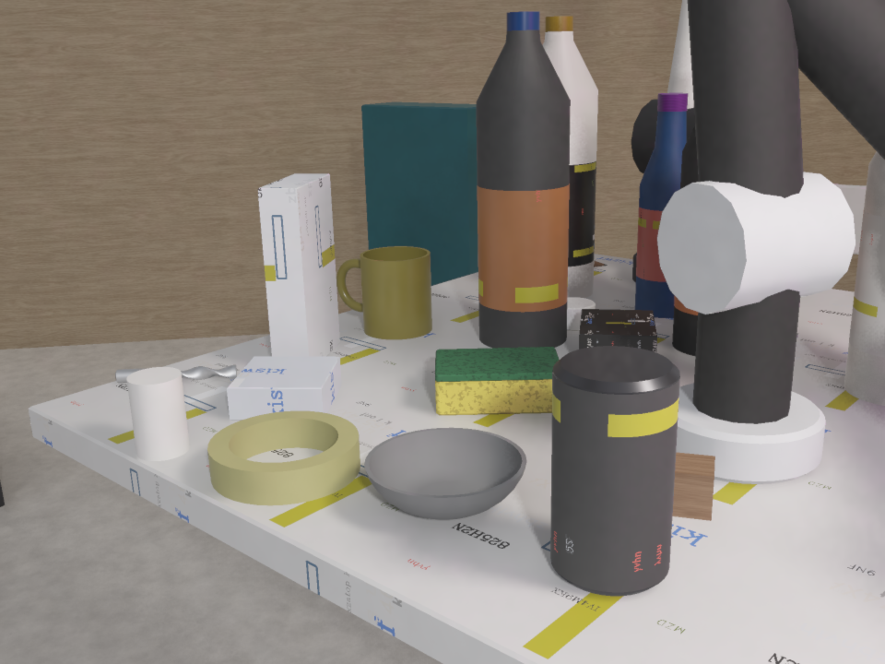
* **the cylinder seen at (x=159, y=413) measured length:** 2.7 inches
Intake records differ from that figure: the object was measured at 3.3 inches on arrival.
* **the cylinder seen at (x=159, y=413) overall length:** 3.3 inches
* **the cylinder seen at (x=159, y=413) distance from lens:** 32.3 inches
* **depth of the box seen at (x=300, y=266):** 39.7 inches
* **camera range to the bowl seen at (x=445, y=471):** 30.7 inches
